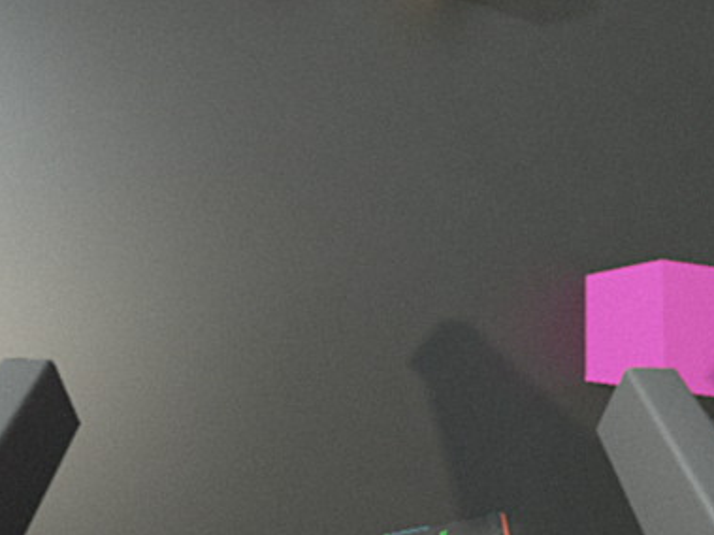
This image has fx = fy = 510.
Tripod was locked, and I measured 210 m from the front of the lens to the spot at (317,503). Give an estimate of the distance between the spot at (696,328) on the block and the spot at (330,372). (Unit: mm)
~141 millimetres
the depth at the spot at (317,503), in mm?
210 m can't be right. It looks like about 212 millimetres.
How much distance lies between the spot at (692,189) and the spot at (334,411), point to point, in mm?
~208 millimetres
